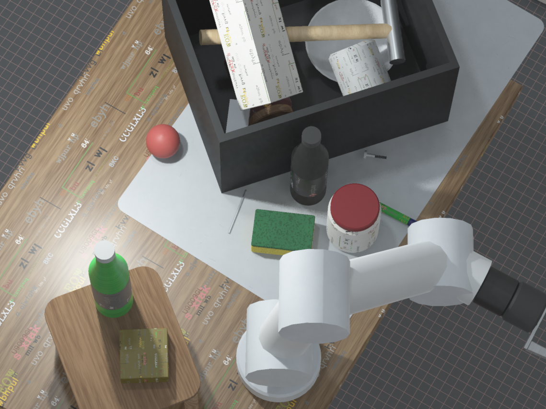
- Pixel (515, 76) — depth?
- 4.48m.
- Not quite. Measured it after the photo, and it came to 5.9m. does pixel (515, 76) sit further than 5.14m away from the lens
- Yes.
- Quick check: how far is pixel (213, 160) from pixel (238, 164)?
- 0.09m.
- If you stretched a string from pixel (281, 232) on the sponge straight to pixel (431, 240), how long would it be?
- 0.36m.
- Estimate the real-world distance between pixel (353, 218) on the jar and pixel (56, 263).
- 0.65m.
